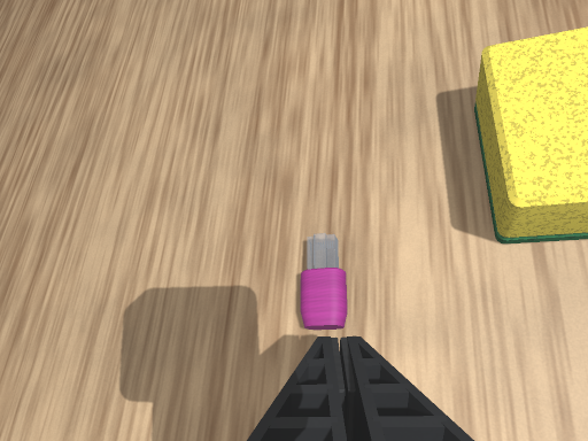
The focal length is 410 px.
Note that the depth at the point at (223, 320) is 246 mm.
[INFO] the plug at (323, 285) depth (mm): 218
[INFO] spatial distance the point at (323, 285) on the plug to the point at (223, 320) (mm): 70
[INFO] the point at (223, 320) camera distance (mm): 246
